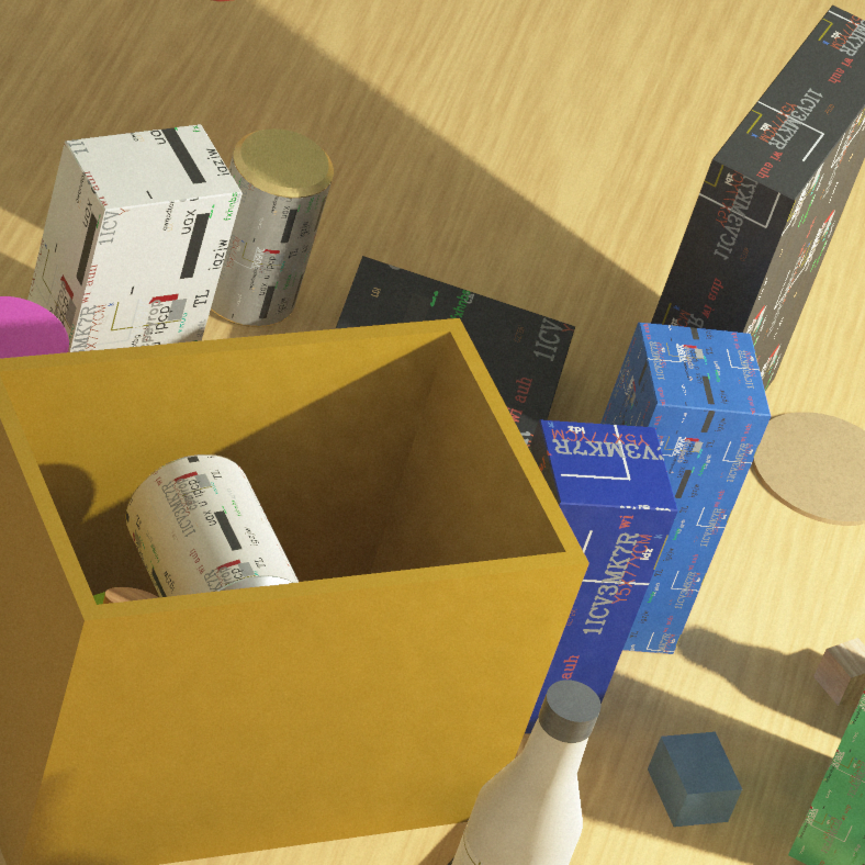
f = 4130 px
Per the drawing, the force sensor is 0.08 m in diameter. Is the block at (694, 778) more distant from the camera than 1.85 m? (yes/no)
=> Yes
